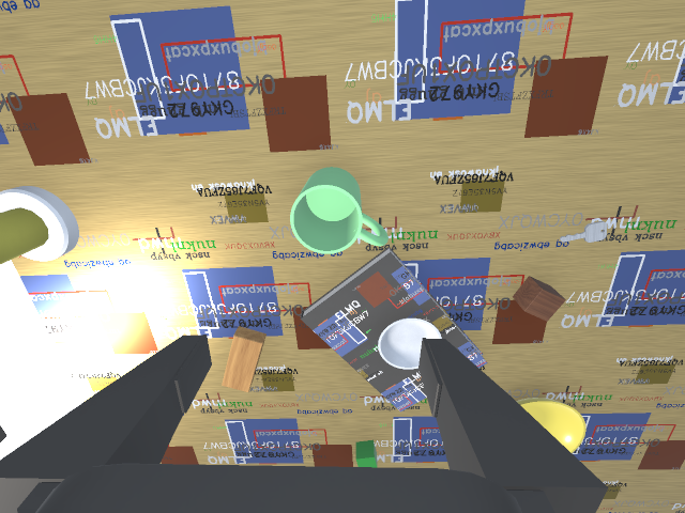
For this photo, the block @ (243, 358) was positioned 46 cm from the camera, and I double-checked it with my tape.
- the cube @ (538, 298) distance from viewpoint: 39 cm
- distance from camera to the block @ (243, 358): 46 cm
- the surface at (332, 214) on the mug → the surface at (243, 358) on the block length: 24 cm
